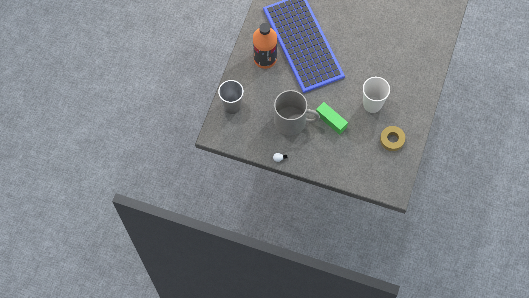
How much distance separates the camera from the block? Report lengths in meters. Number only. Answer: 2.51
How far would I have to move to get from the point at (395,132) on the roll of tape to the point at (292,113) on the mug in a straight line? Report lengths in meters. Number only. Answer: 0.3
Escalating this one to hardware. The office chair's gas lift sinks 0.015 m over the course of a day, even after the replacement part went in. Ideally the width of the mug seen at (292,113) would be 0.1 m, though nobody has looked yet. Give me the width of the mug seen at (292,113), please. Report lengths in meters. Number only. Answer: 0.11
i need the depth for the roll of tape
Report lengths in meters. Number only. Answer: 2.51
